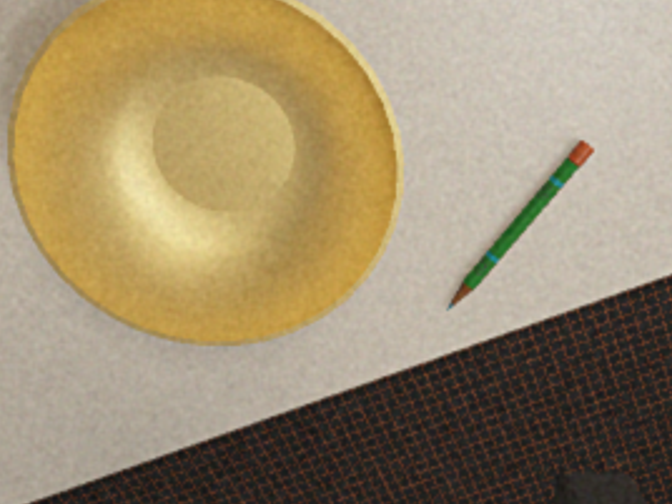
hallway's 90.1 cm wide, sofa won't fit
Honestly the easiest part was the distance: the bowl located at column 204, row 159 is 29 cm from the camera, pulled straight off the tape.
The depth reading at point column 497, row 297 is 31.7 cm.
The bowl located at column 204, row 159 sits 29 cm from the camera.
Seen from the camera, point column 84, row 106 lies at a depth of 27.1 cm.
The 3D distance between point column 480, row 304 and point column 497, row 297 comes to 0.8 cm.
